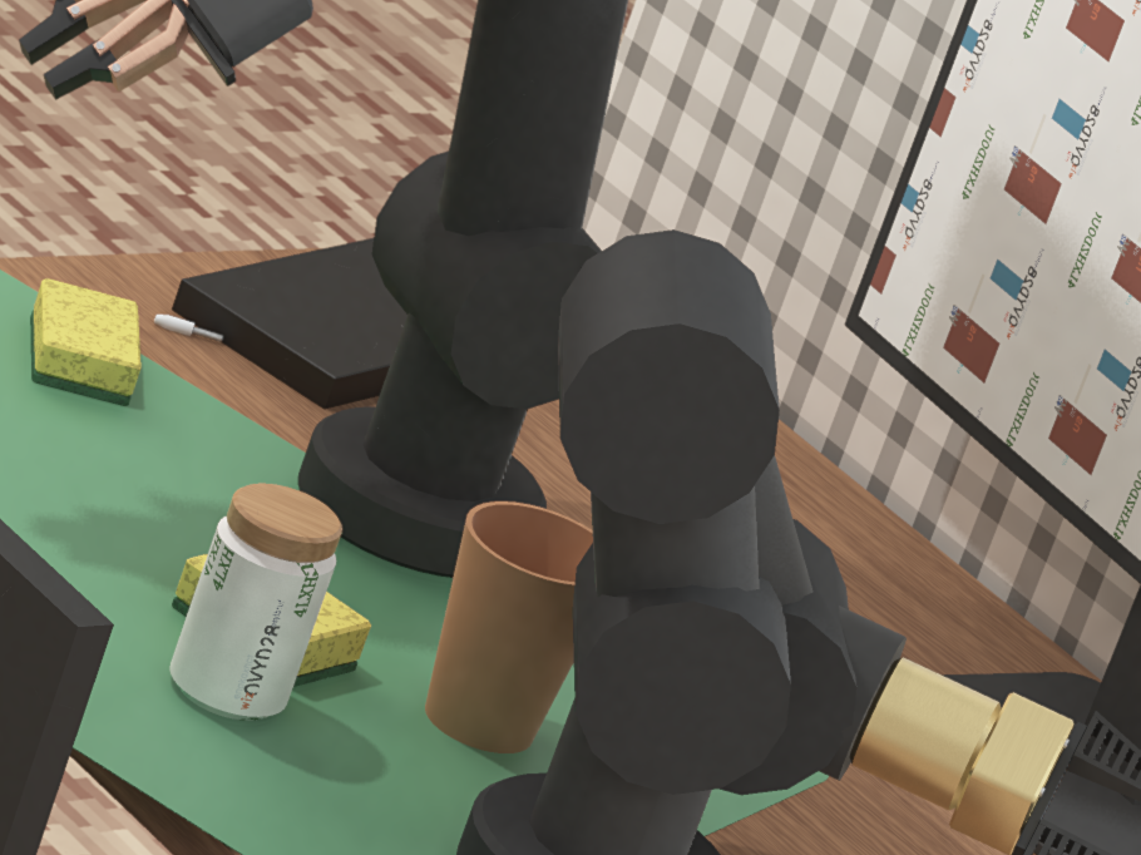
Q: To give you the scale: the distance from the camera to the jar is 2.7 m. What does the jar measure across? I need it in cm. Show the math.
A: Distance from the camera = 270.0 cm (given)
Opposite edges: (198, 582), (315, 622)
Size in pixels = sqrt((315 - 198)^2 + (622 - 582)^2) = 124 px
Focal length ≈ 7280 px
Physical size = distance from the camera * size in pixels / focal length = 270.0 * 124 / 7280 = 4.6 cm
